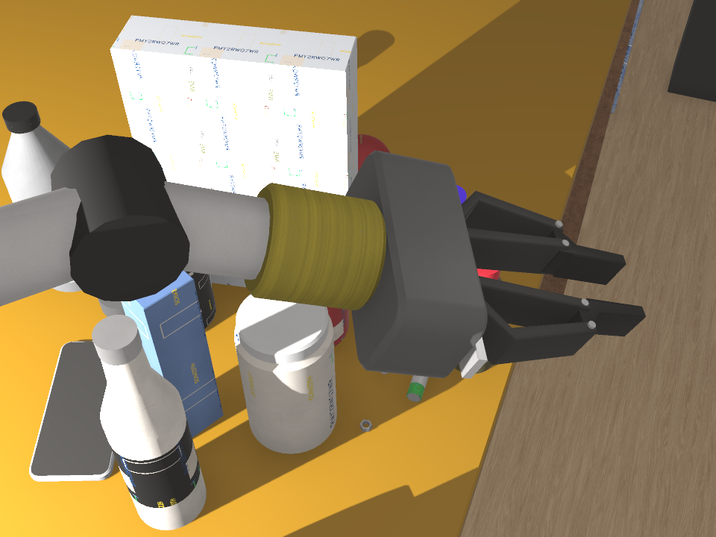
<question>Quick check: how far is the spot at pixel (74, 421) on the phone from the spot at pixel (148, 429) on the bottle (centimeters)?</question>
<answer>Roughly 20.1 cm</answer>
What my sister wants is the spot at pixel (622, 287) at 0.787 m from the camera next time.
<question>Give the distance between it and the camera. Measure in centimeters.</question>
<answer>Roughly 213.5 cm</answer>
